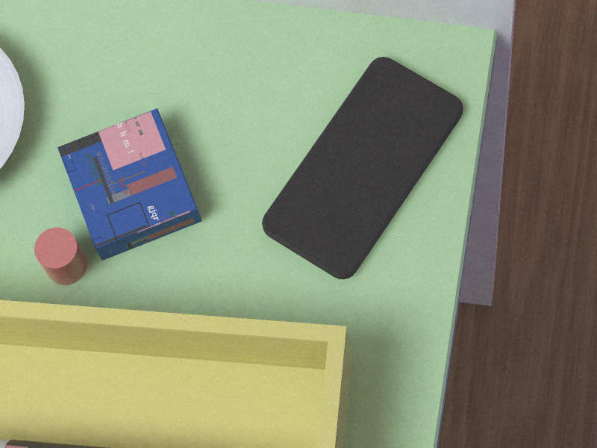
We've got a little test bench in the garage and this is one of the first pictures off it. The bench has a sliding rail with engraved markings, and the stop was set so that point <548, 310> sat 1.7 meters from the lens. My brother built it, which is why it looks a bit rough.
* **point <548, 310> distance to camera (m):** 1.7
